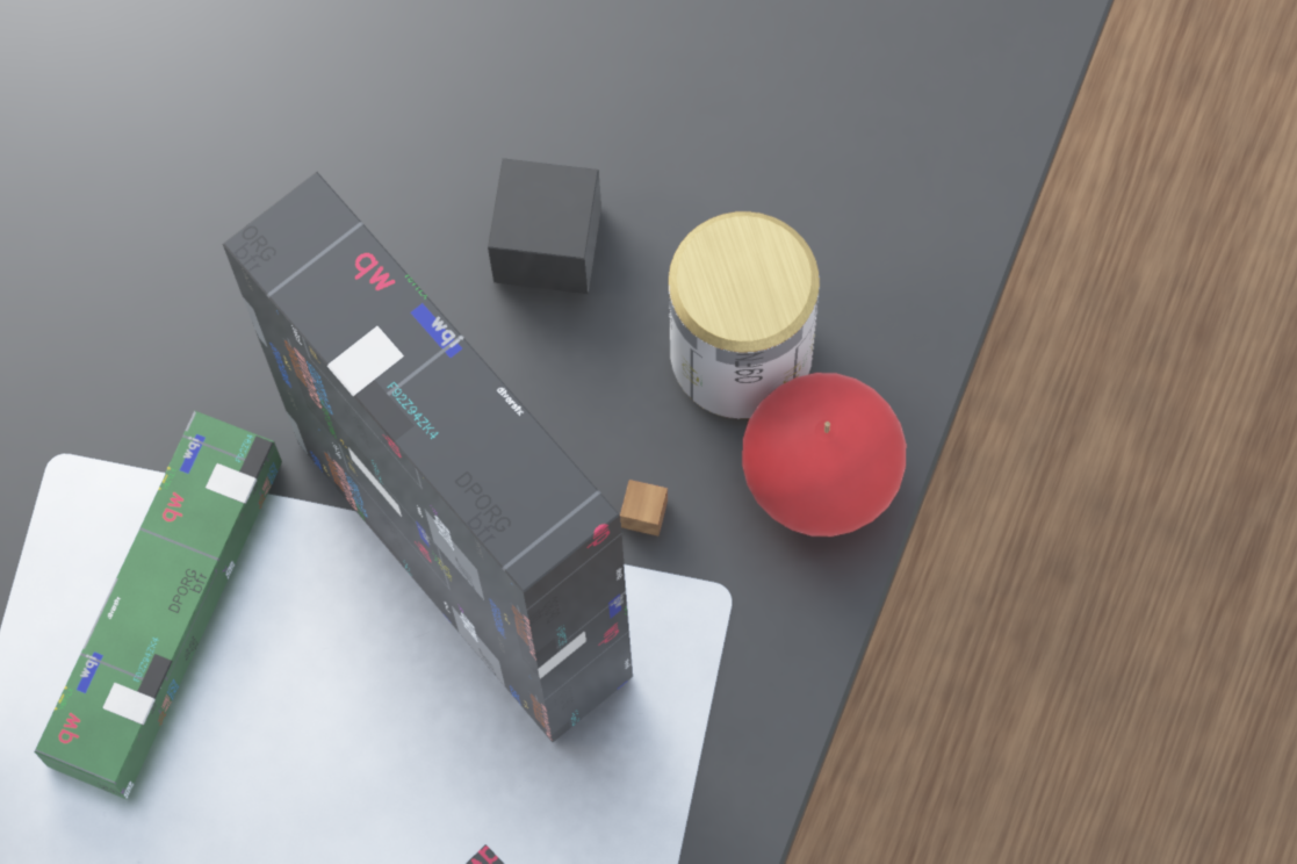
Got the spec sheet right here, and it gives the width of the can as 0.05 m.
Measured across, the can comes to 0.05 m.
